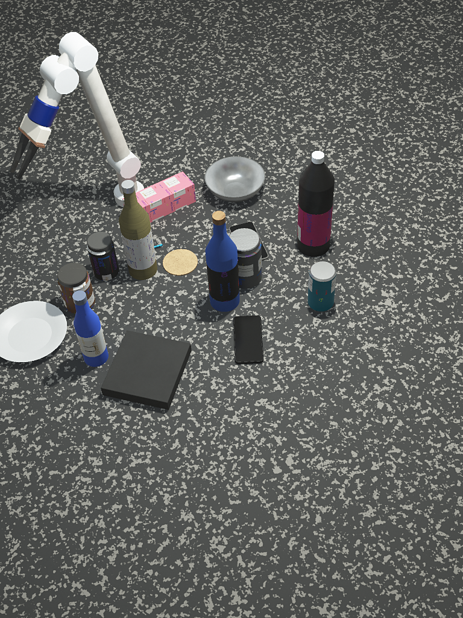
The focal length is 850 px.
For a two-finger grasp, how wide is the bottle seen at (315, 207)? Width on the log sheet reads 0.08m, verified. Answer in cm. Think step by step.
Actual size = 8.0 cm (as stated)
So the width is 8.0 cm.
